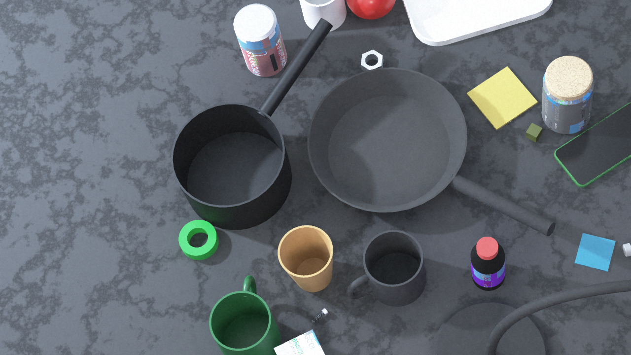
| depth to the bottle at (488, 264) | 2 m. |
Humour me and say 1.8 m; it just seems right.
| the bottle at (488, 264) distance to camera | 2 m. |
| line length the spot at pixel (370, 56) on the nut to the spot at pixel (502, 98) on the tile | 0.2 m. |
